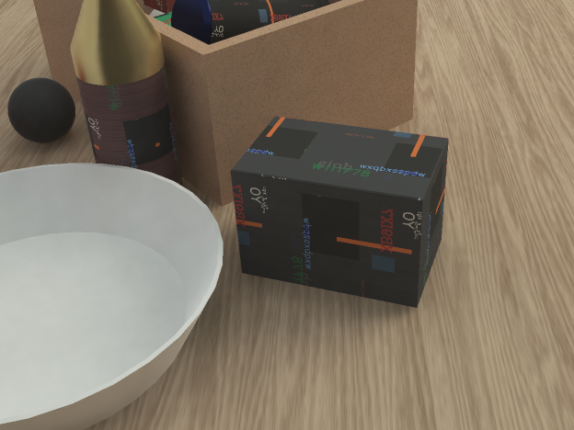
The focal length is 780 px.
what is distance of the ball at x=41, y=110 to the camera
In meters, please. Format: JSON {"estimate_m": 0.64}
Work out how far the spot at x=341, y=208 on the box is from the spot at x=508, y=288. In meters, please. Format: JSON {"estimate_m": 0.122}
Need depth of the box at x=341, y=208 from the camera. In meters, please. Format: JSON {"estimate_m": 0.453}
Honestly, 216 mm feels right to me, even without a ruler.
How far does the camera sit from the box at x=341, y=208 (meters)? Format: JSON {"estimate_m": 0.453}
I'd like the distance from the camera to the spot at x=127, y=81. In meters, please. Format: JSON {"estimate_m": 0.513}
